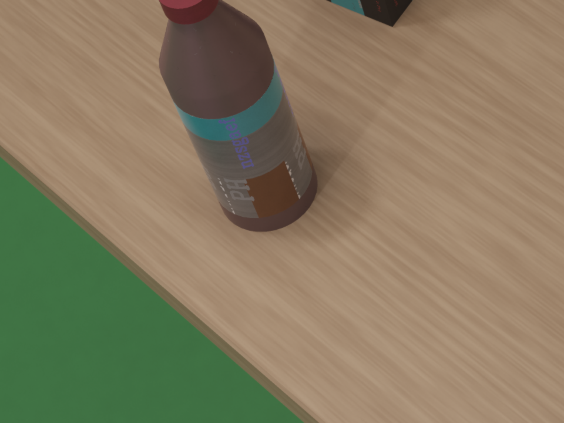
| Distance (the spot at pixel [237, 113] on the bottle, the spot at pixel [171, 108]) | 0.165 m |
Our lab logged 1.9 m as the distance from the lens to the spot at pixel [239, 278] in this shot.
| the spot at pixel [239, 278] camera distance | 1.9 m |
